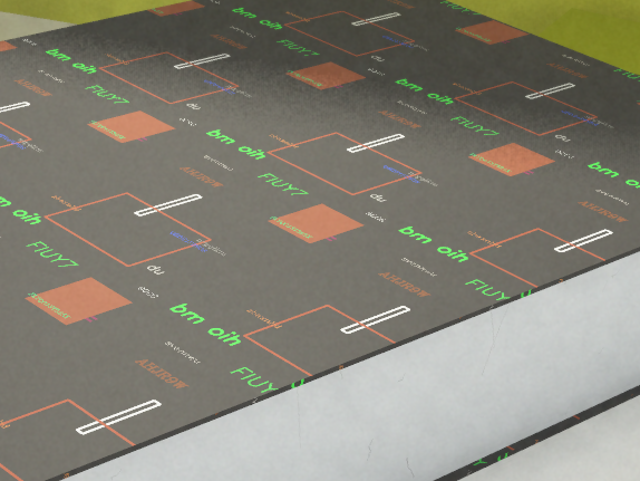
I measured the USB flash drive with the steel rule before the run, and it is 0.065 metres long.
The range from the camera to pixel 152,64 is 0.42 metres.
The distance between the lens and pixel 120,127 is 0.39 metres.
